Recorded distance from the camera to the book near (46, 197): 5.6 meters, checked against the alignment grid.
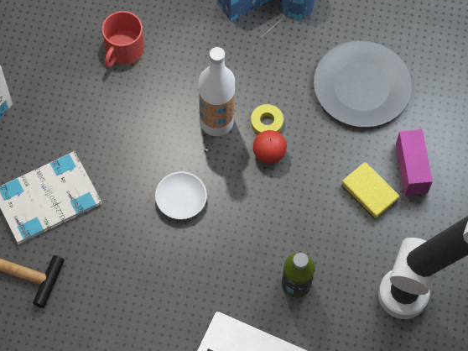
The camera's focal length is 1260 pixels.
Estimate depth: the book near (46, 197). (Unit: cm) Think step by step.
Distance from the camera ≈ 560.0 cm (as stated)
There's nothing to calculate: the depth is 560.0 cm.
